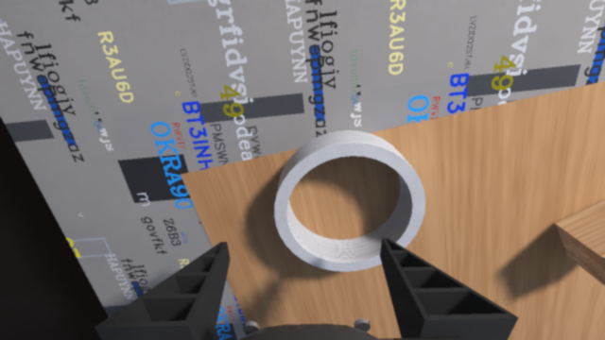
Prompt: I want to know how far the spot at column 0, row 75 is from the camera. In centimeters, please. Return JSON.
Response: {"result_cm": 16}

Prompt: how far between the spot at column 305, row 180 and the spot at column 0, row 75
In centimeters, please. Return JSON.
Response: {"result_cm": 19}

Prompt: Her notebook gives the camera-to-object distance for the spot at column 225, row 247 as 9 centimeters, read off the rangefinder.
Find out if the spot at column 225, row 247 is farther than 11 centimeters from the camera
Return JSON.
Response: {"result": false}

